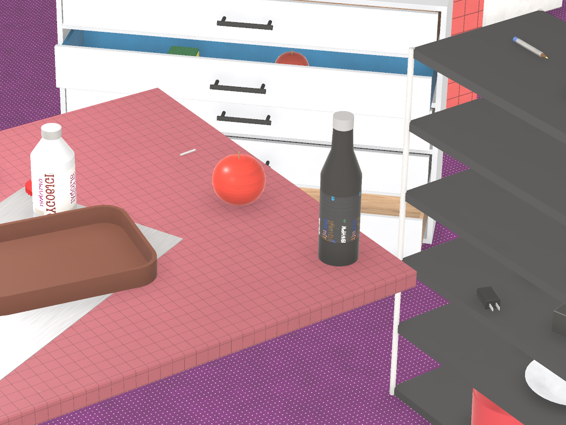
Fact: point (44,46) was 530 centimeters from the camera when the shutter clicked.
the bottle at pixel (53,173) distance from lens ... 286 centimeters.
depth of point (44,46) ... 530 centimeters.
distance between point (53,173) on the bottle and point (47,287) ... 23 centimeters.
